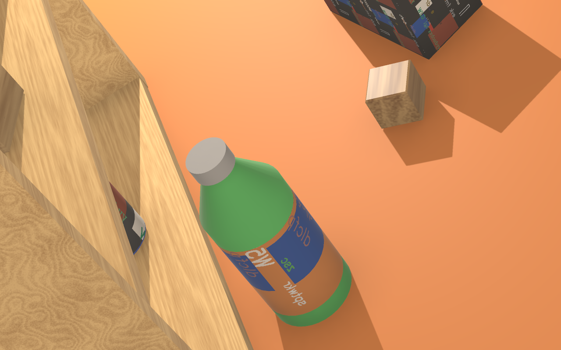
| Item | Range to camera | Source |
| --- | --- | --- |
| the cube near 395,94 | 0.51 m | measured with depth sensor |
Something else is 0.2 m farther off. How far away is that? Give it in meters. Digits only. 0.71
